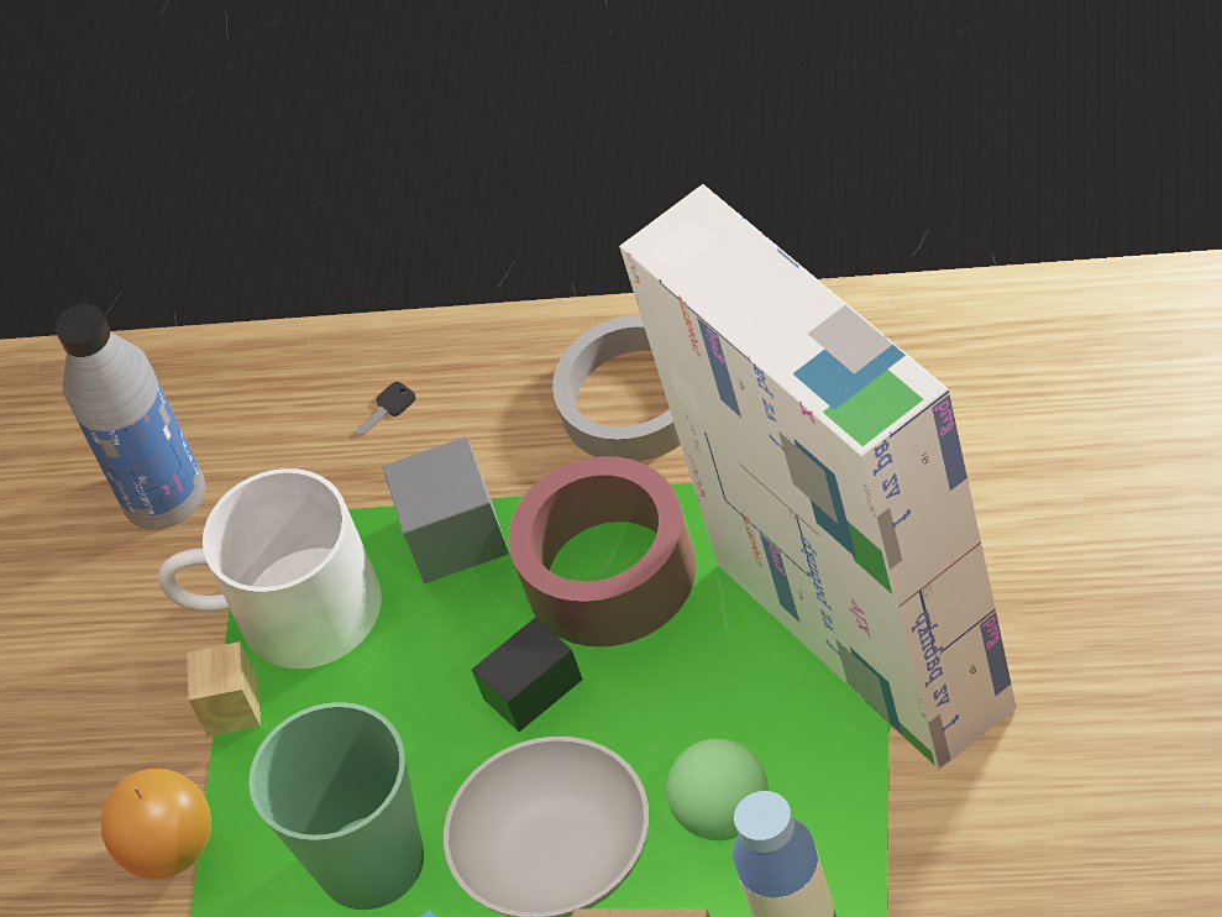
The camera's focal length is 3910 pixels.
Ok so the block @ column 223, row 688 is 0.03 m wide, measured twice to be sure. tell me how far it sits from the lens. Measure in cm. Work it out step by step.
Actual size = 3.0 cm (your figure)
Opposite edges: (188, 696), (257, 682)
Size in pixels = sqrt((257 - 188)^2 + (696 - 682)^2) = 70 px
Depth = focal length * actual size / size in pixels = 3910 * 3.0 / 70 = 167.6 cm
